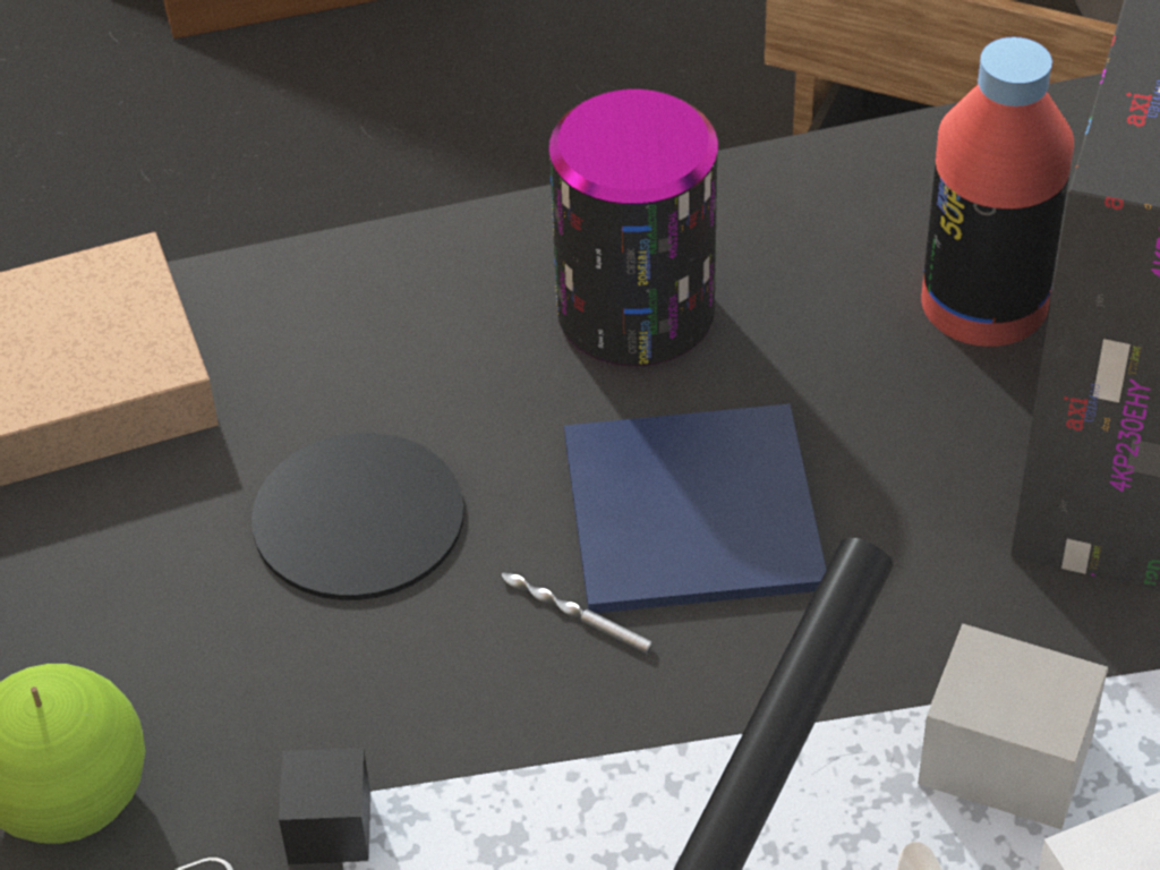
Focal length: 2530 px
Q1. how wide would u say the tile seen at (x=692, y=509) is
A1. 10.2 centimeters

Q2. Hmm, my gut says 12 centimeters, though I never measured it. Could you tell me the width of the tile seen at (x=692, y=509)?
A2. 10.2 centimeters

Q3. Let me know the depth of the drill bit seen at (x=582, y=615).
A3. 106.5 centimeters

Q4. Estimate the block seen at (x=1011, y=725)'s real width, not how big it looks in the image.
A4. 6.2 centimeters

